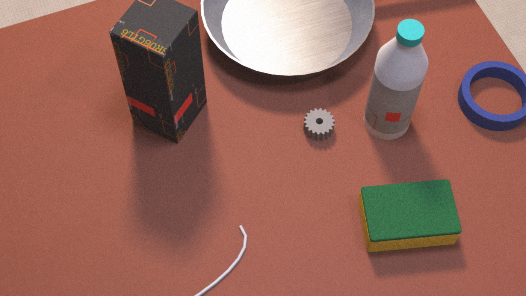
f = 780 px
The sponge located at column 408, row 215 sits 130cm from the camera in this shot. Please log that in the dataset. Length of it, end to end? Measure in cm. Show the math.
Distance ≈ 130.0 cm, as given
Endpoints: (361, 219), (457, 210)
Span in the image = √((457 - 361)² + (219 - 210)²) = 96 px
True span = distance × span in the image / focal length = 130.0 × 96 / 780 = 16.0 cm
